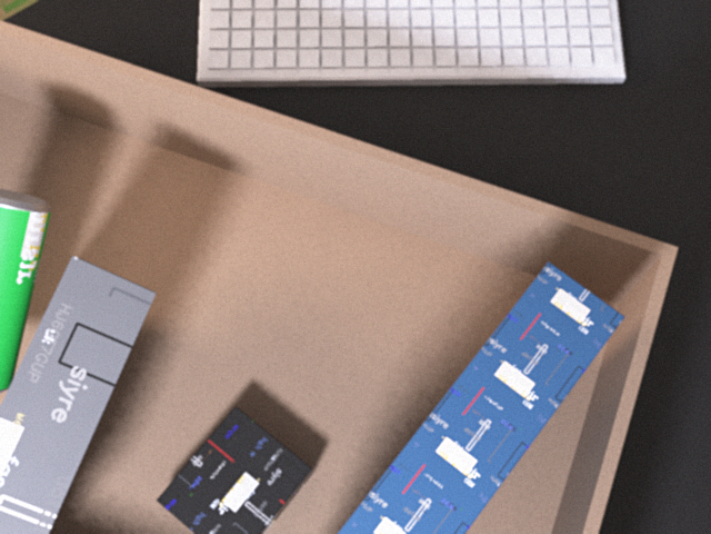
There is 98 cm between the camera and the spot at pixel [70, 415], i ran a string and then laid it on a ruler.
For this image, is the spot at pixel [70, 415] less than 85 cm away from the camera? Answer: No.
